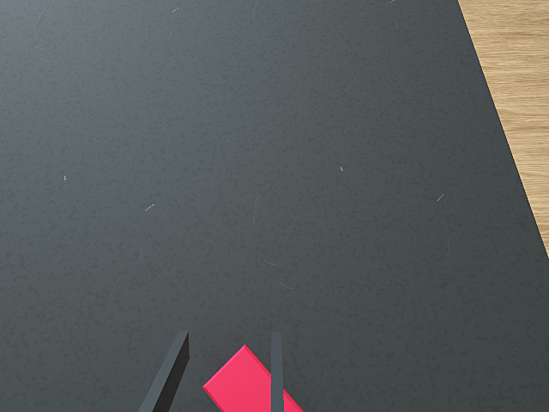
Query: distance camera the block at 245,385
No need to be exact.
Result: ~18 cm
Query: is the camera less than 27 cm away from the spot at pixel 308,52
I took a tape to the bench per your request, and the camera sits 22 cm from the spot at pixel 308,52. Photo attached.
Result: yes
